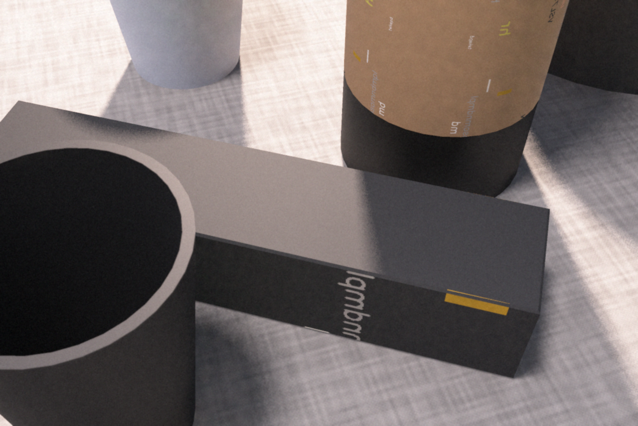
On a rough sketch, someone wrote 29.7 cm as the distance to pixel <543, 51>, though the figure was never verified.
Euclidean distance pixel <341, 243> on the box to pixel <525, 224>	5.9 cm
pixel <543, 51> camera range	24.6 cm
